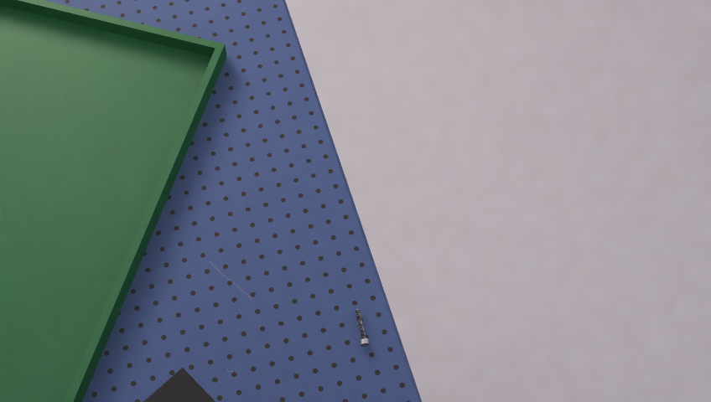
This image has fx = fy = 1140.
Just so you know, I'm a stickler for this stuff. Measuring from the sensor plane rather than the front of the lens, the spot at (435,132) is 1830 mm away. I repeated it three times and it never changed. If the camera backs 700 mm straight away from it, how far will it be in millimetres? 2530 mm
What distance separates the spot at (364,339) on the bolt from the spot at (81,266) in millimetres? 199 mm
